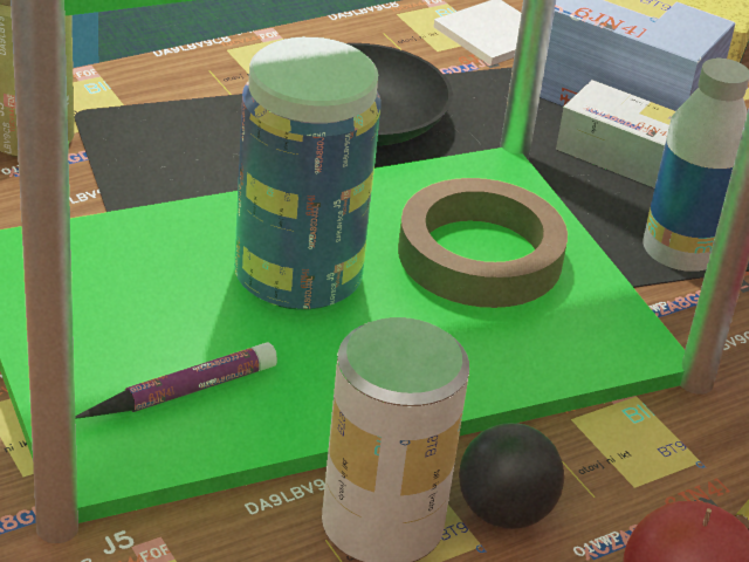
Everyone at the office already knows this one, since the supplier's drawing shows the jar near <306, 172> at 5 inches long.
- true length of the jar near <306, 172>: 5 inches
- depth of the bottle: 32.9 inches
